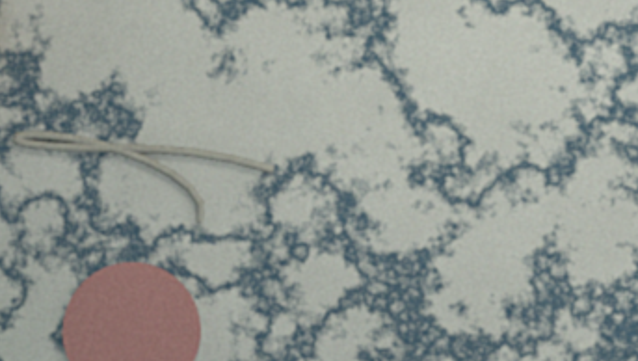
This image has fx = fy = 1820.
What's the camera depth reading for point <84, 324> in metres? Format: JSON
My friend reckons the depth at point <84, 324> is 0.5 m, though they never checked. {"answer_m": 1.3}
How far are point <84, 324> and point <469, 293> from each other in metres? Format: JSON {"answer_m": 0.3}
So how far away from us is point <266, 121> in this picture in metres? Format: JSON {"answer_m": 1.3}
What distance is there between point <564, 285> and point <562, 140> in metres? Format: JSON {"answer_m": 0.1}
